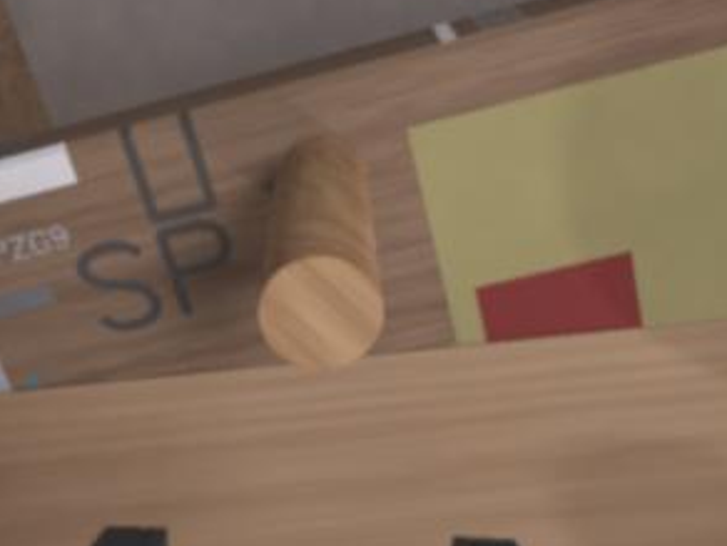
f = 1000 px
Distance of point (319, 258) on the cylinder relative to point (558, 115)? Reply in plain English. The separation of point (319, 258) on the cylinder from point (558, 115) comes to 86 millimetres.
A straight line from point (319, 258) on the cylinder to point (558, 115) would be 86 millimetres long.

